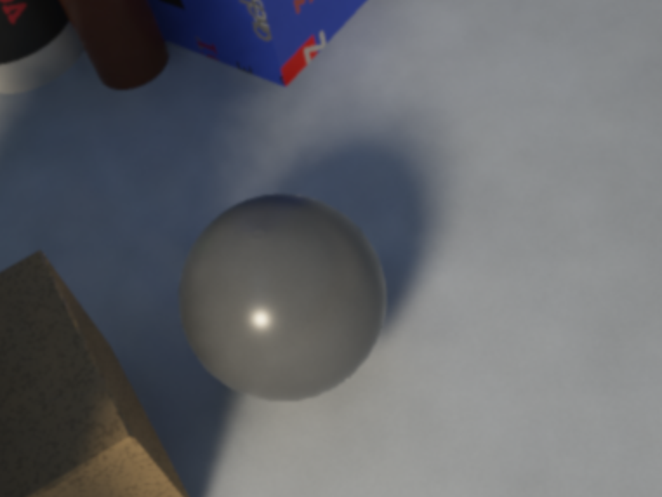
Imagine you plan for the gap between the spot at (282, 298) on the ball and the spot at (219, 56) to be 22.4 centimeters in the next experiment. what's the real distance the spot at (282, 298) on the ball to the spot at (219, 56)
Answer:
16.1 centimeters
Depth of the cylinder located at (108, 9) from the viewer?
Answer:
32.2 centimeters
